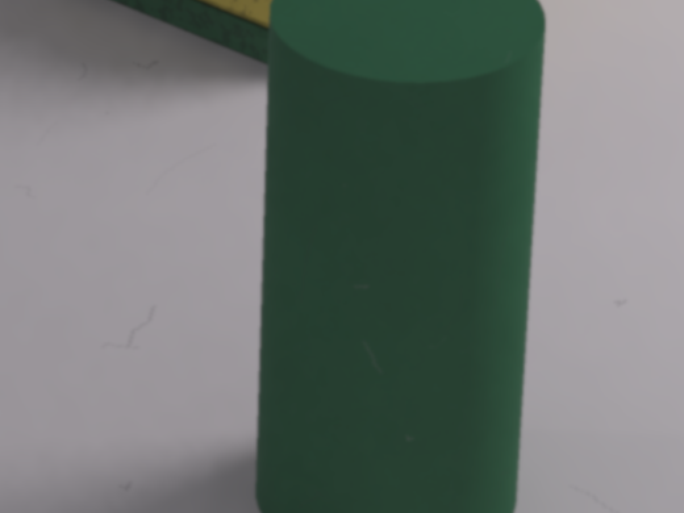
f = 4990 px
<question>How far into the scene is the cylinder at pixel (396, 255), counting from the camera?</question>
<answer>I'd estimate 64.2 cm.</answer>
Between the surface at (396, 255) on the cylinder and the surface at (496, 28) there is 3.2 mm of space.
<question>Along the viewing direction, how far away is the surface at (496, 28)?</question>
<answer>64.2 cm from the camera.</answer>
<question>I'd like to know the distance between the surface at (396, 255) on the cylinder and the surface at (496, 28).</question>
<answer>Roughly 3.2 cm. The 3.2 mm figure must have the wrong number or unit.</answer>
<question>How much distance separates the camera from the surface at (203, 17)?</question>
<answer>Maybe 78.8 cm.</answer>
